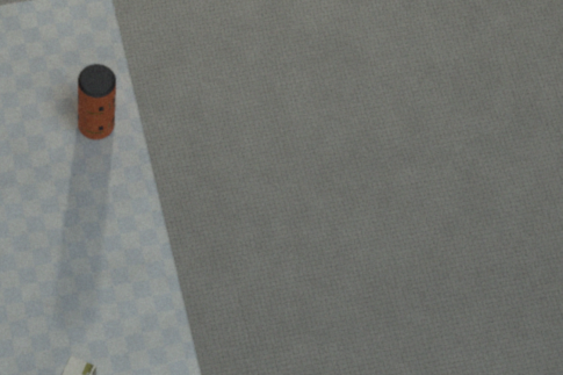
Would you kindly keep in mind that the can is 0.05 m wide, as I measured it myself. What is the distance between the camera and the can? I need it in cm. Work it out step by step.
Physical span ≈ 5.0 cm (as stated)
Edges: (78, 102), (115, 102)
Span in pixels = 115 − 78 = 37 px
Focal length ≈ 2150 px
Distance from the camera = focal length × physical span ÷ span in pixels = 2150 × 5.0 ÷ 37 = 290.5 cm
